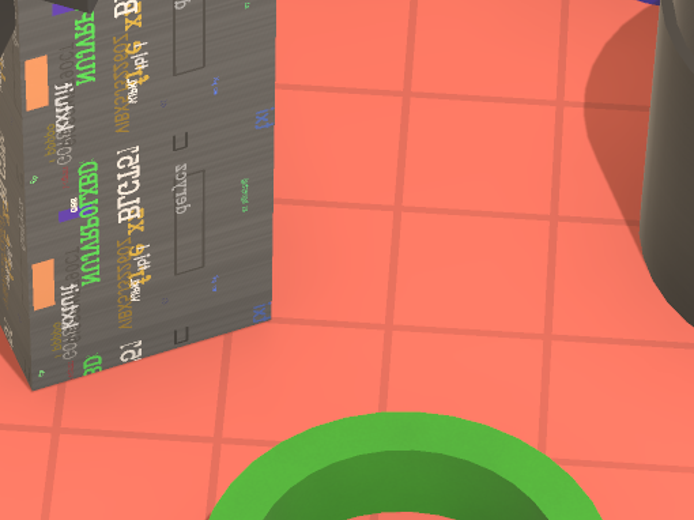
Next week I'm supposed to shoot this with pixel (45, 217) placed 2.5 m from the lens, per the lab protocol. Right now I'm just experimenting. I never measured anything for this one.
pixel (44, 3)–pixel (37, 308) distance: 0.11 m.
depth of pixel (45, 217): 1.31 m.
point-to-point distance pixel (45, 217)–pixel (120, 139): 0.03 m.
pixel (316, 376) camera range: 1.36 m.
